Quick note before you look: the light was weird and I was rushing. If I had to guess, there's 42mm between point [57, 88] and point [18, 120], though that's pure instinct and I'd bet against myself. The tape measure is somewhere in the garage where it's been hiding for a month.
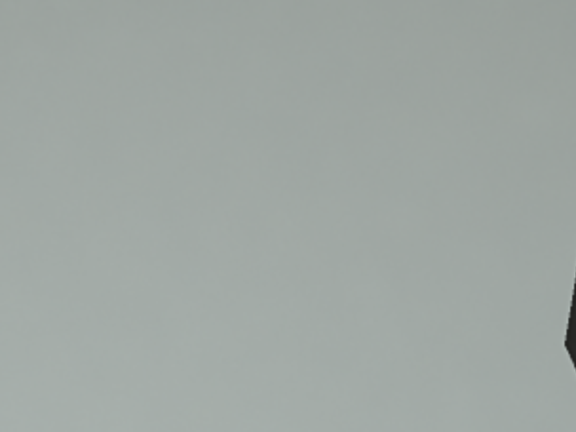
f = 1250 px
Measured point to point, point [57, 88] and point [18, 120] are 11mm apart.
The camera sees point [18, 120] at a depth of 259mm.
